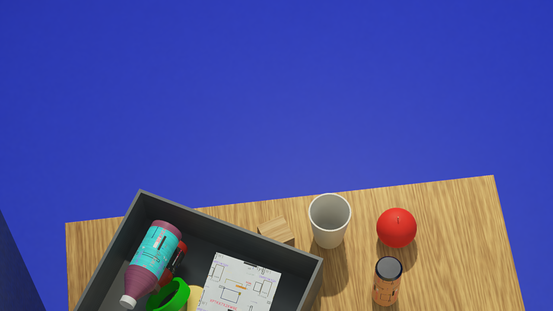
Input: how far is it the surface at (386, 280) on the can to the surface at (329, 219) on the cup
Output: It comes to 0.24 metres.
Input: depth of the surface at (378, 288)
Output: 2.45 metres from the camera.
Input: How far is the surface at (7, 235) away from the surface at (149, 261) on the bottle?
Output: I get 0.37 metres.
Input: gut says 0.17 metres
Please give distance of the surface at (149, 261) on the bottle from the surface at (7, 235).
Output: approx 0.37 metres
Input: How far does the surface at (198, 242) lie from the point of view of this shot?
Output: I'd estimate 2.59 metres.
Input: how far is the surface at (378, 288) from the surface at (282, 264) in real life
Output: I get 0.21 metres.
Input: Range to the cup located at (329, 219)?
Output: About 2.59 metres from the camera.
